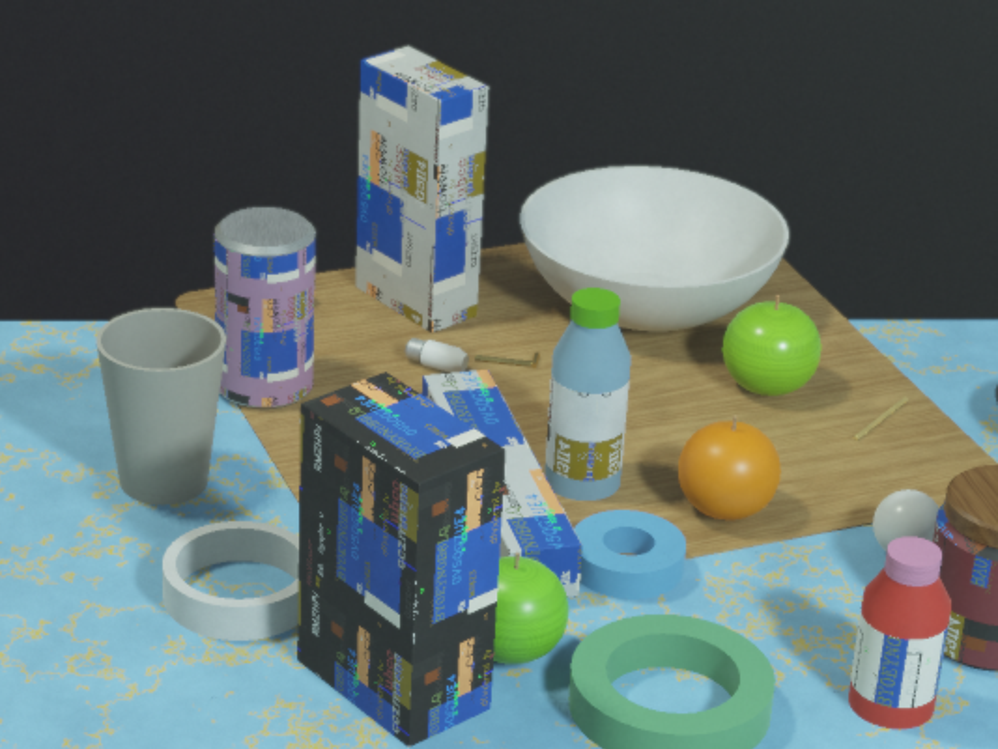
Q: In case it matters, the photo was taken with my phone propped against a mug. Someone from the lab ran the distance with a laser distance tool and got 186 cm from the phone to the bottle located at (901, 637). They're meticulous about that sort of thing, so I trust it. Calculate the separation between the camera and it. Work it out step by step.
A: Distance ≈ 186.0 cm (from the question)
There's nothing to calculate: the depth is 186.0 cm.
